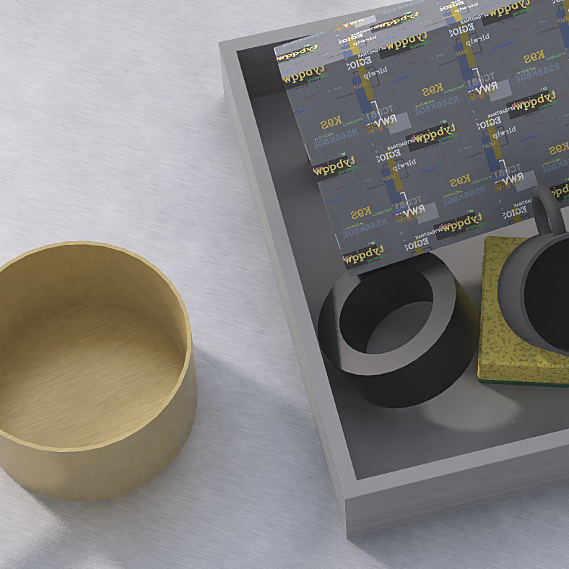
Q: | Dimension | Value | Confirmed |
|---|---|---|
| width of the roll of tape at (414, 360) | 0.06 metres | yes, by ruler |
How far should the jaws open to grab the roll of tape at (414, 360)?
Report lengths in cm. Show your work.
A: Actual size = 6.0 cm (your figure)
No estimate is needed, so the answer is 6.0 cm.
